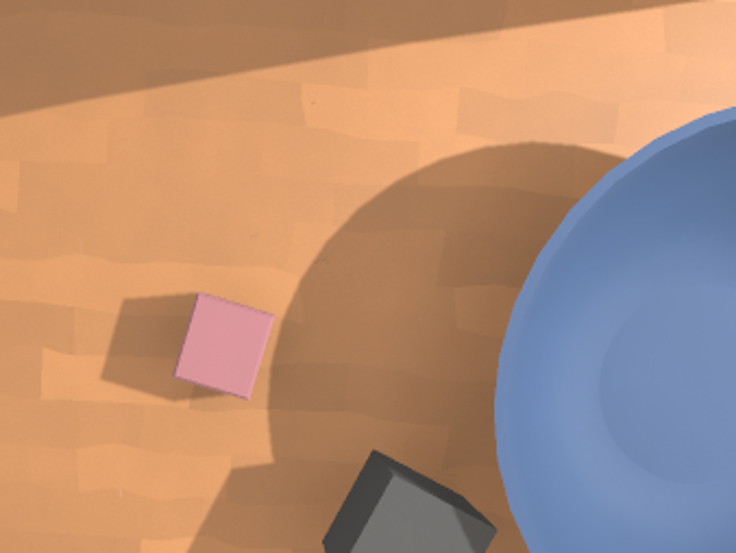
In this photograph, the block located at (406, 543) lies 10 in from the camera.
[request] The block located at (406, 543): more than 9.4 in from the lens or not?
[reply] Yep.
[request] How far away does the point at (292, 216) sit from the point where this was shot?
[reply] ~11.7 in.
